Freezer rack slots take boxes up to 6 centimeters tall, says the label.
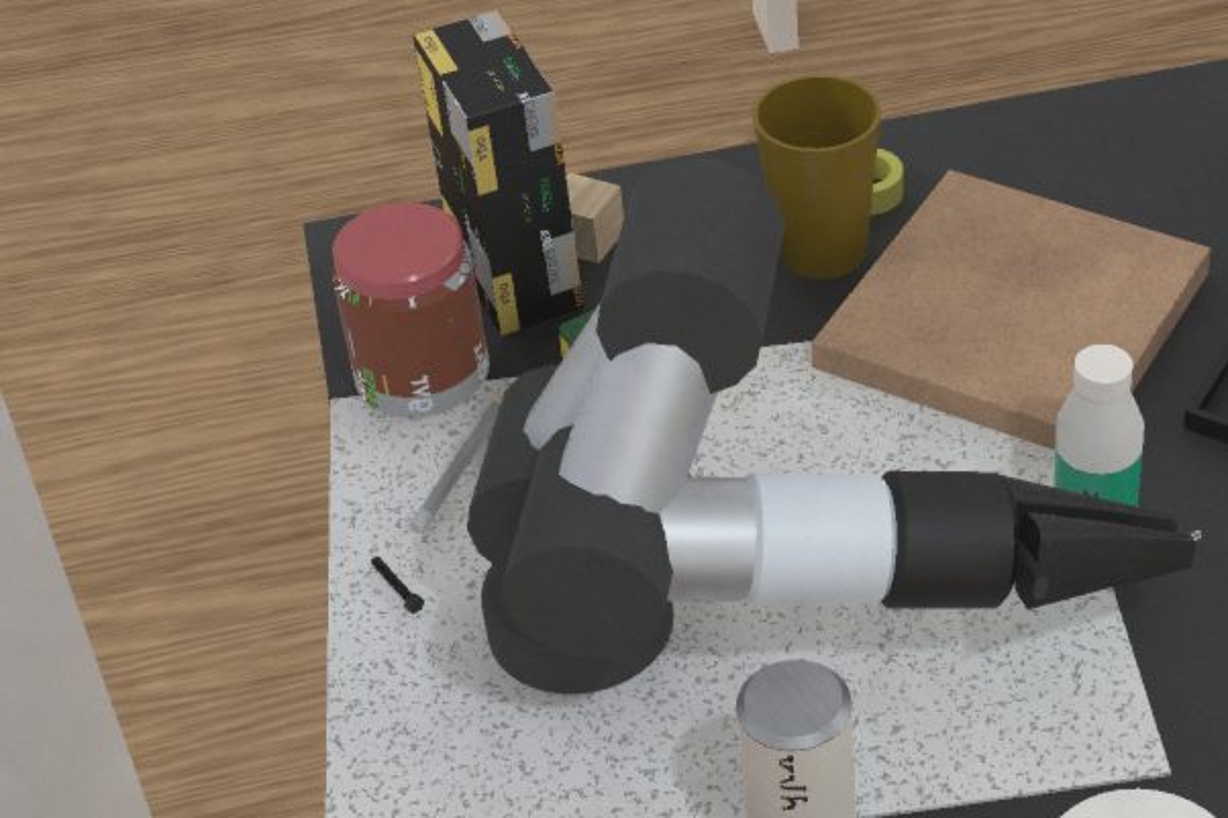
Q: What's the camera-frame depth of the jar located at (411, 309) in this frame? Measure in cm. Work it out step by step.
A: Physical size ≈ 7.8 cm
Opposite edges: (343, 322), (477, 295)
Size in pixels = √((477 - 343)² + (322 - 295)²) = 137 px
Focal length ≈ 2410 px
Distance = focal length · physical size / size in pixels = 2410 · 7.8 / 137 = 137.2 cm
